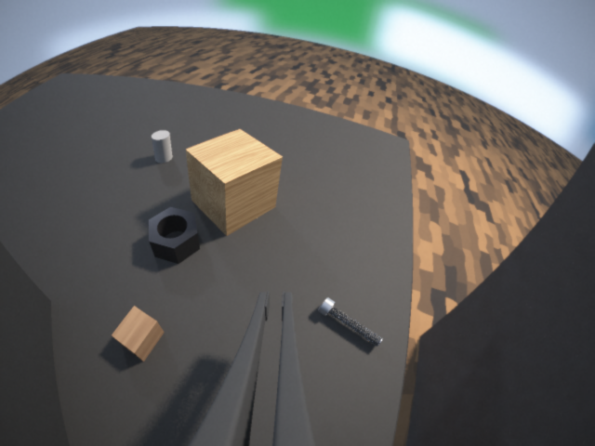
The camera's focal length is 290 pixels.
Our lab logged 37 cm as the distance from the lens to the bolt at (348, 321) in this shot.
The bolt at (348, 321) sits 37 cm from the camera.
